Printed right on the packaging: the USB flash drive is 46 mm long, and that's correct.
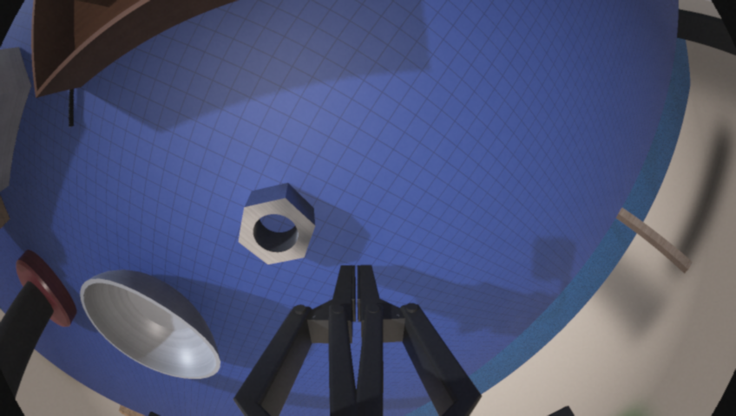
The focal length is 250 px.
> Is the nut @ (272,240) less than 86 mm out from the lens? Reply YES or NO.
NO
